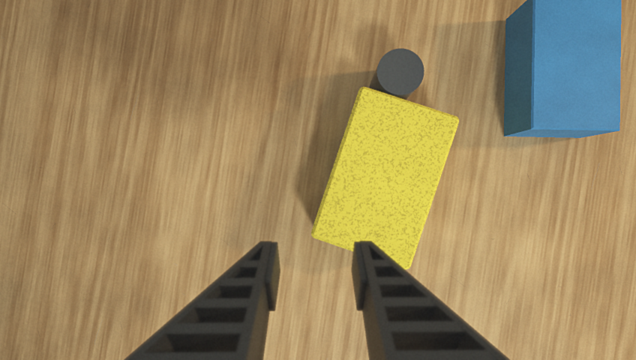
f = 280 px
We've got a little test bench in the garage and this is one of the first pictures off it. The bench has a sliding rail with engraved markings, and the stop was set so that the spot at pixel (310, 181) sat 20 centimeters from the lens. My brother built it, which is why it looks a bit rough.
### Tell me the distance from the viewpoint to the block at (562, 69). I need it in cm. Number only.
16.8

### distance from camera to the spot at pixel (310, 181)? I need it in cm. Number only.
20

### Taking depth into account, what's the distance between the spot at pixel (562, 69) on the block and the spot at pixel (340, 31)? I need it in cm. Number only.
14.1

